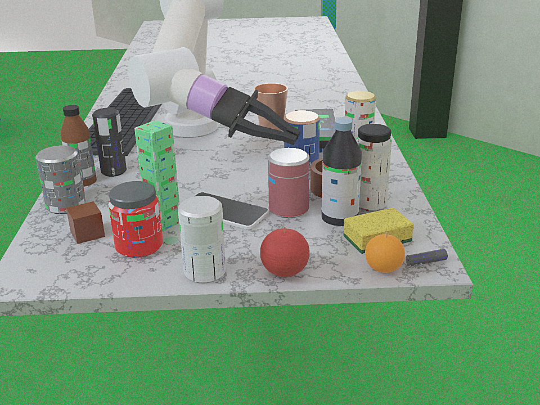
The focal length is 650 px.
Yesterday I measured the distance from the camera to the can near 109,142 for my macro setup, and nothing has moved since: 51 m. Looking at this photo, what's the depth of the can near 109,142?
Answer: About 51.3 inches, going by the photo. Is 51 m a typo?
